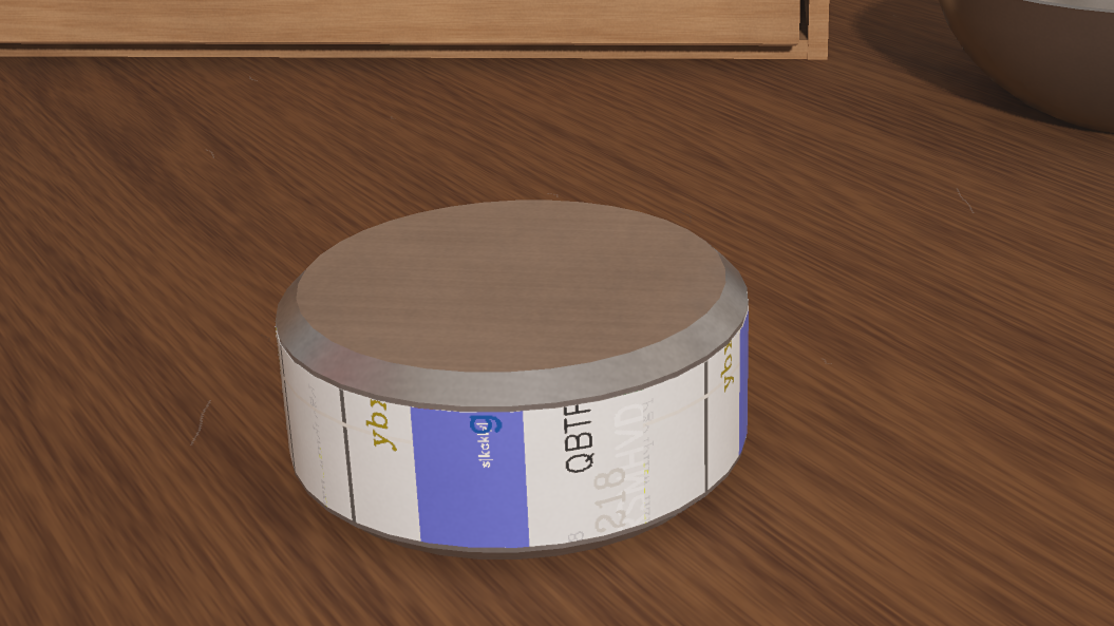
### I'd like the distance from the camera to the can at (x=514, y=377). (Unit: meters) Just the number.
0.254

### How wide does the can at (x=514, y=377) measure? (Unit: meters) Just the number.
0.081

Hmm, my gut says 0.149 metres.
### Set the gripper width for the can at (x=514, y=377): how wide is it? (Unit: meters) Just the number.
0.081

